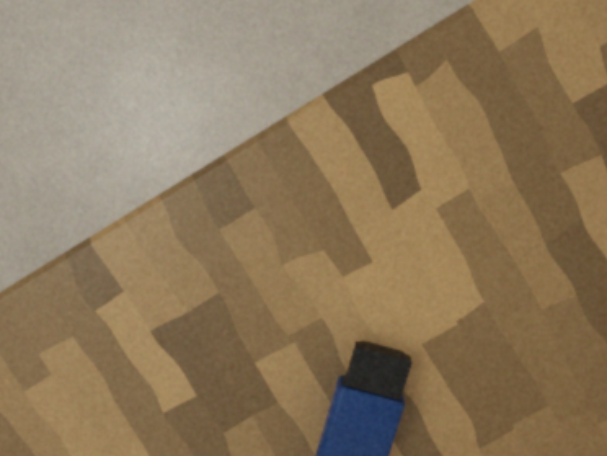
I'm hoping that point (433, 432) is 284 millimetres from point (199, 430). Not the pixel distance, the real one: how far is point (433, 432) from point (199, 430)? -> I'd say 67 millimetres.
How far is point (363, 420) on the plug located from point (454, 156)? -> My estimate is 74 millimetres.
